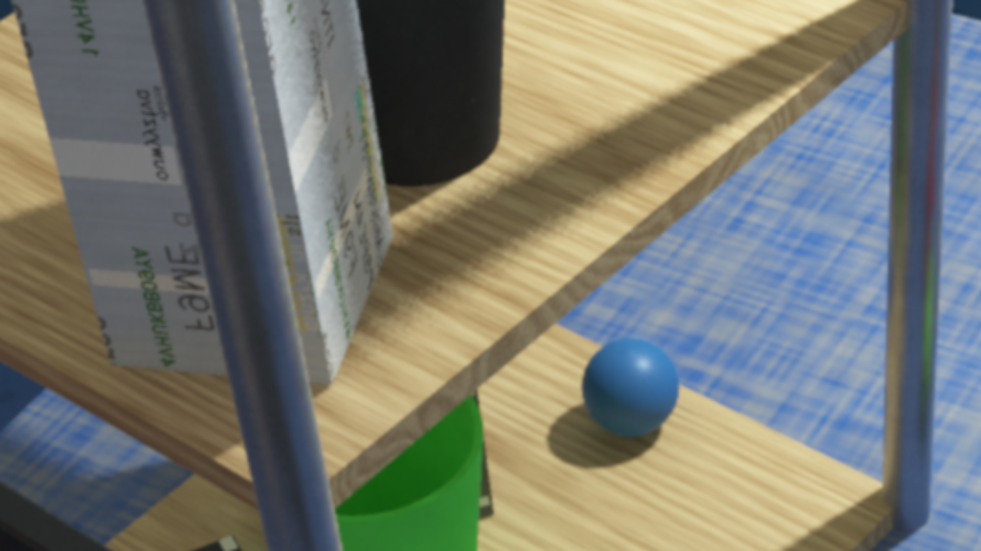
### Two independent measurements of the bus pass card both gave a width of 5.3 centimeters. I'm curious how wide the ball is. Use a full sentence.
The span of the ball from edge to edge is 4.1 centimeters.

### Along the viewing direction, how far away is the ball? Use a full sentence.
Relative to the camera, the ball sits at a depth of 103.2 centimeters.

